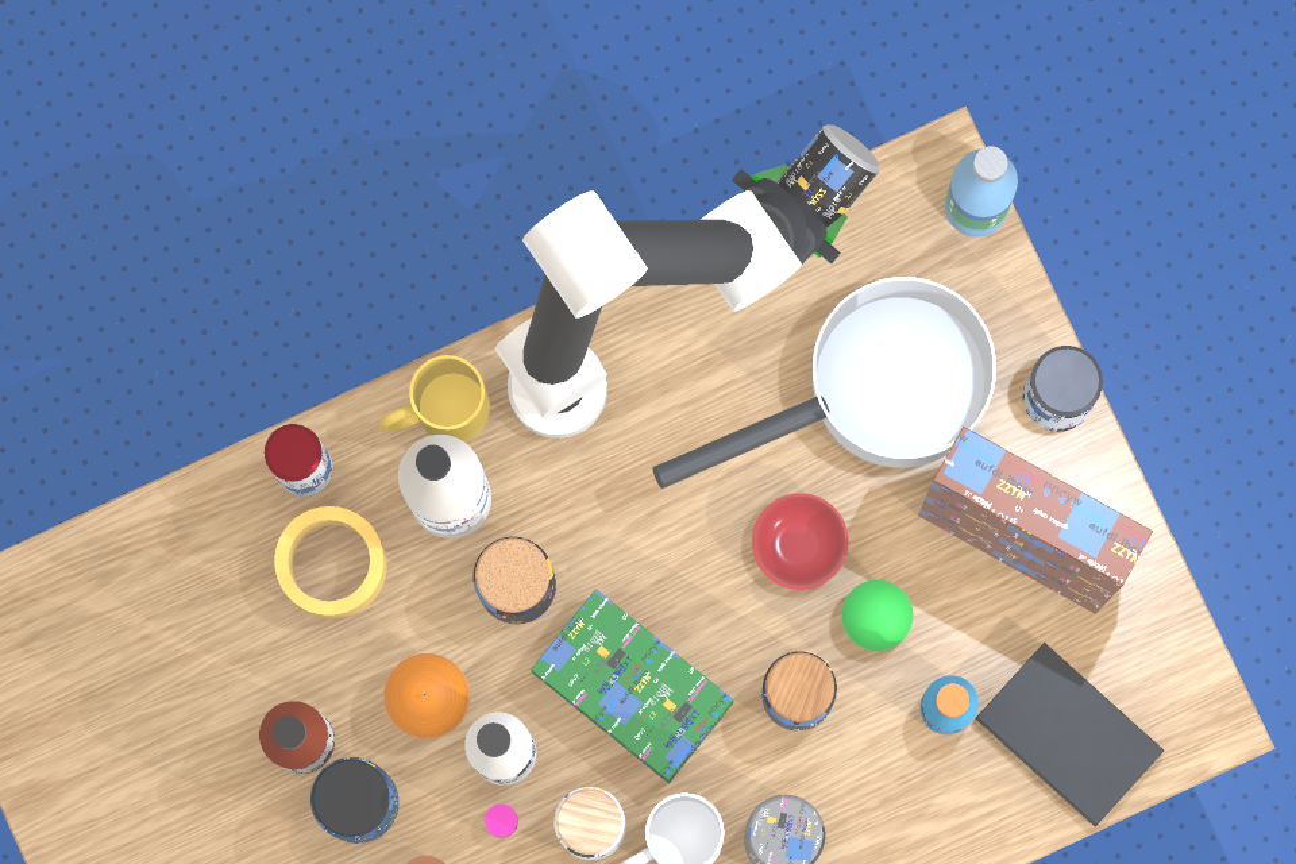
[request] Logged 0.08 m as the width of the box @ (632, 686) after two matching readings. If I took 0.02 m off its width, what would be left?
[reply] That comes to 0.06 m.
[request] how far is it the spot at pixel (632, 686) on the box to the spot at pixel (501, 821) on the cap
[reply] Measured point to point, the spot at pixel (632, 686) on the box and the spot at pixel (501, 821) on the cap are 0.15 m apart.
